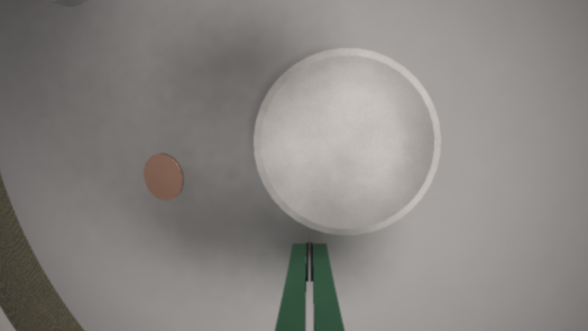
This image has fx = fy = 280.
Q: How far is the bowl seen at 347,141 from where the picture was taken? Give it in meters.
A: The z-distance from the camera to the bowl seen at 347,141 is 0.119 m.
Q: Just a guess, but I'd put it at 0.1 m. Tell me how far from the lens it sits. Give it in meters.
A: The bowl seen at 347,141 has a depth from the camera of 0.119 m.
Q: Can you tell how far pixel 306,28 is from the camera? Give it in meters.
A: Seen from the camera, pixel 306,28 lies at a depth of 0.115 m.
